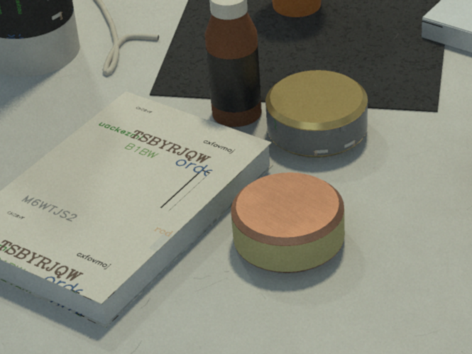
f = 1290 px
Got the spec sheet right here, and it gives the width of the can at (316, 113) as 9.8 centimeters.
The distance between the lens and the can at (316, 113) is 124 centimeters.
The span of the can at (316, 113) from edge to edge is 9.8 centimeters.
